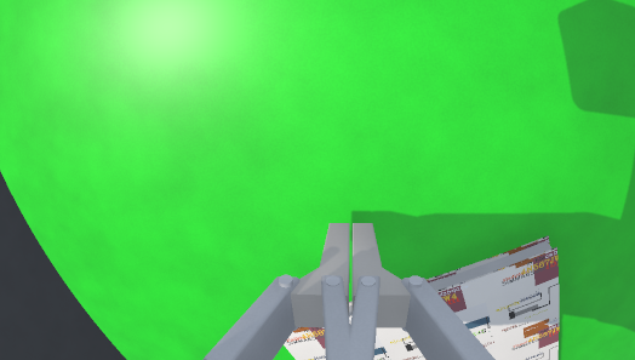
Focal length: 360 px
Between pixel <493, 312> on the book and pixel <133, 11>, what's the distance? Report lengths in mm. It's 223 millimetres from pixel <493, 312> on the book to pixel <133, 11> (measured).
223 millimetres
